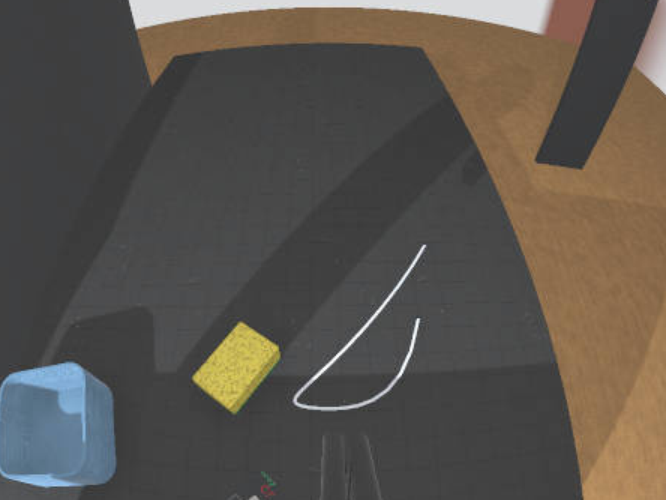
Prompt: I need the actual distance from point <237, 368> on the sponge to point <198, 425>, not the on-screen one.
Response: About 0.086 m apart.

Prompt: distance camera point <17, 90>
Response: Maybe 0.505 m.

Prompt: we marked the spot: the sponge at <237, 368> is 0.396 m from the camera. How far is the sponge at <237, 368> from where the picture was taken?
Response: It's 0.396 m.

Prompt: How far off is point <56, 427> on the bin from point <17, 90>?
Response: Straight line: 0.606 m.

